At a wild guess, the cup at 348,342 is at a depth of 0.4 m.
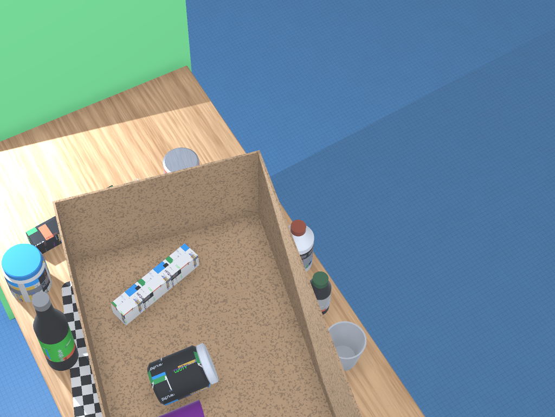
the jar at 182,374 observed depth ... 1.78 m
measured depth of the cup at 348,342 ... 1.9 m
